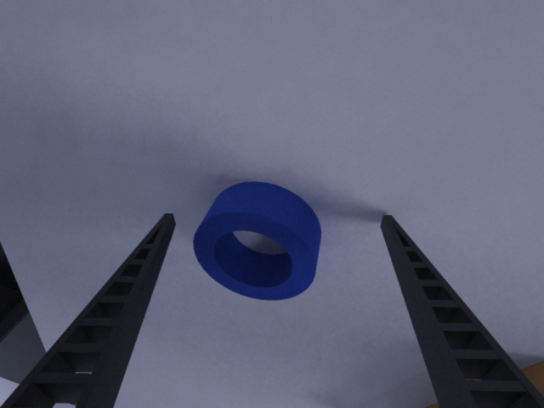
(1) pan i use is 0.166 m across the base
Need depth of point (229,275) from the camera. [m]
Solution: about 0.133 m
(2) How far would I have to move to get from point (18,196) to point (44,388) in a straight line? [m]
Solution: about 0.133 m
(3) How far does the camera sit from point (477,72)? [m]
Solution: about 0.084 m
